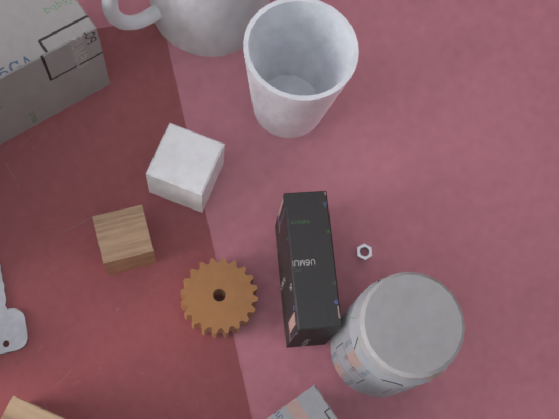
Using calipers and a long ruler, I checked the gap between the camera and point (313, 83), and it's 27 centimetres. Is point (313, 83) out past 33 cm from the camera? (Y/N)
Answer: N
